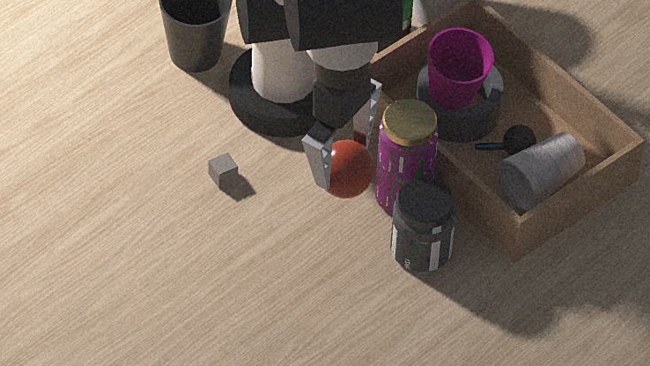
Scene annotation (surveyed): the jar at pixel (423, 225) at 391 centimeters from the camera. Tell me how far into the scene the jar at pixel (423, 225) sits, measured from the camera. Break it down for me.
Depth ≈ 391.0 cm, as given
No estimate is needed, so the answer is 391.0 cm.
